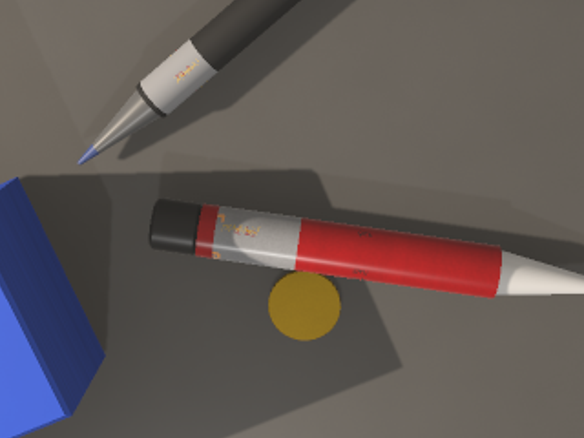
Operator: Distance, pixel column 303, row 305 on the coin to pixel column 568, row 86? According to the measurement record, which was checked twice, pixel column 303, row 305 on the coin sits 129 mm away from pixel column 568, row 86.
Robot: 129 mm
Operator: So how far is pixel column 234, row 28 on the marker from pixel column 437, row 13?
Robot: 75 mm
